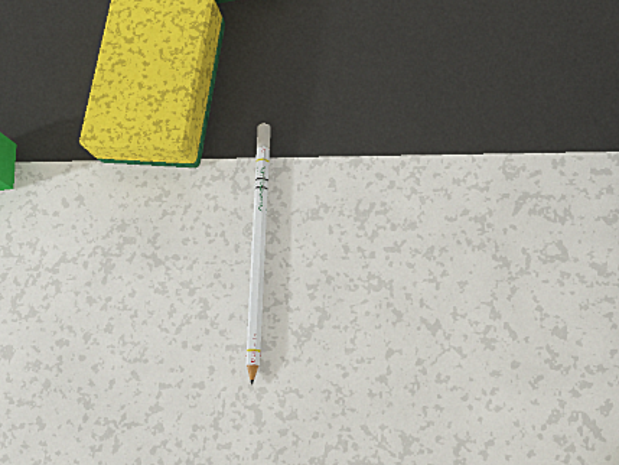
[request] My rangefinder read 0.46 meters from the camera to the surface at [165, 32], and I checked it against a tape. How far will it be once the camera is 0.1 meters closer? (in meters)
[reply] 0.36
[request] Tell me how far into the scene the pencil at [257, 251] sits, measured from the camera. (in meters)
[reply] 0.43
